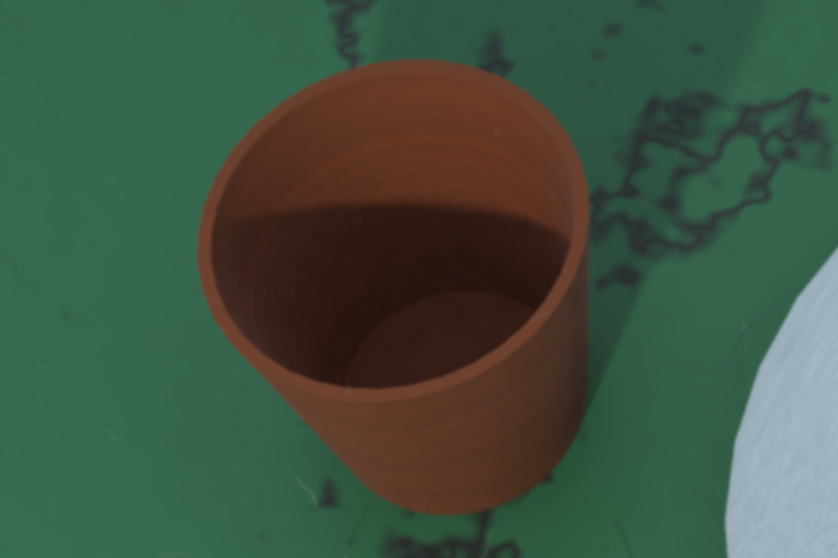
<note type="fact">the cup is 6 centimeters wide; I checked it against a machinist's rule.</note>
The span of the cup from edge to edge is 6 centimeters.
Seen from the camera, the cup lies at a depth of 64.2 centimeters.
